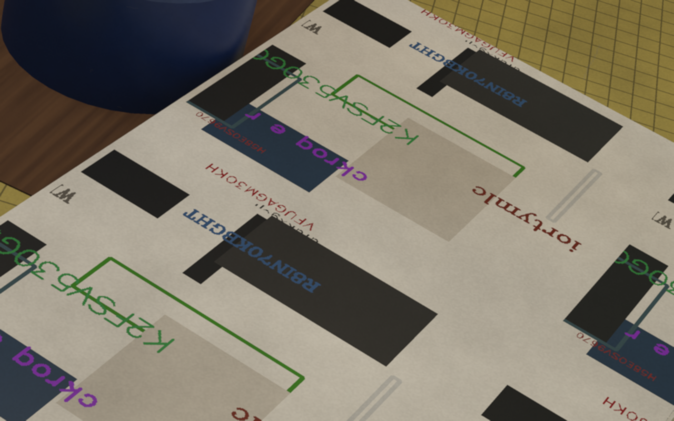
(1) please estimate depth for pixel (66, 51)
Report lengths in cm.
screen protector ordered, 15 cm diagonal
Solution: 51.5 centimetres
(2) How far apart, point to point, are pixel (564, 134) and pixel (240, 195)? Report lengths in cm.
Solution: 11.8 centimetres
